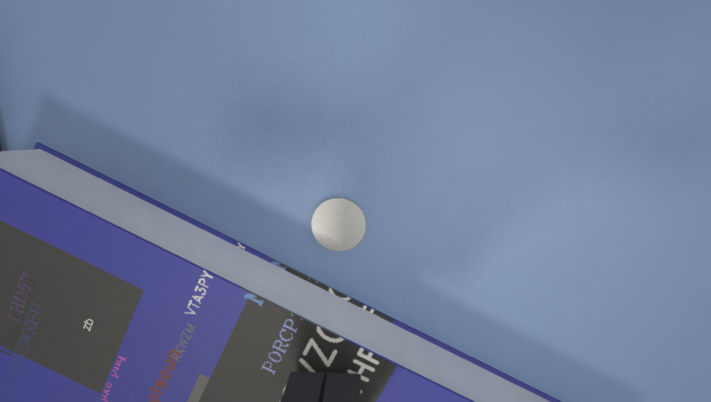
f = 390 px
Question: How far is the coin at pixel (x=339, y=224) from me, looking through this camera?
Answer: 128 mm.

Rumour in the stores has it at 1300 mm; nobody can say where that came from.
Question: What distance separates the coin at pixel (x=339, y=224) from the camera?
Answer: 128 mm.

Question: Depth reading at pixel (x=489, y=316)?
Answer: 133 mm.

